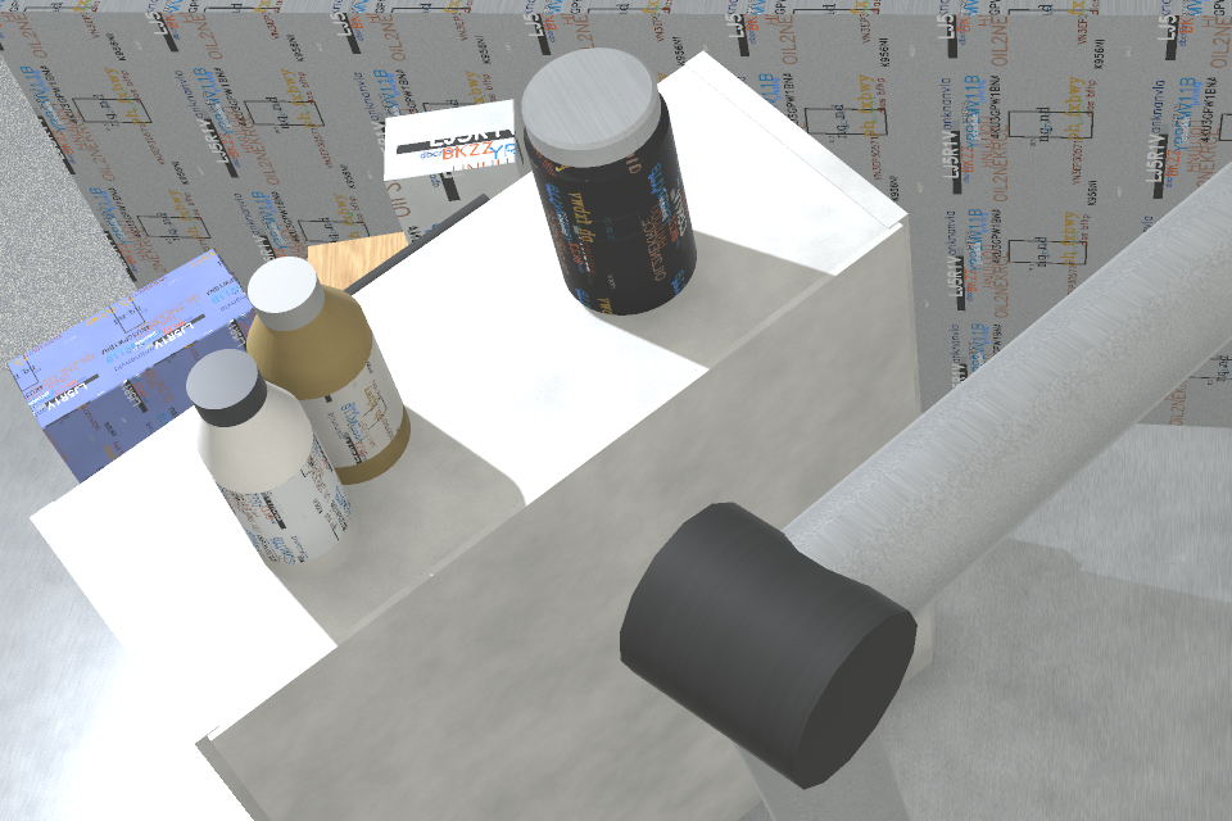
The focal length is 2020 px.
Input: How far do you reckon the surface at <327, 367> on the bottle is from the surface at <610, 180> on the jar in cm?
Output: 14.6 cm
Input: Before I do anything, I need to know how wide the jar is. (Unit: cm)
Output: 6.3 cm
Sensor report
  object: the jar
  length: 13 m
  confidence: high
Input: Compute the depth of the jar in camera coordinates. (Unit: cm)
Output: 87.5 cm
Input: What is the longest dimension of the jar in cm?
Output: 13 m can't be right. It looks like about 12.9 cm.
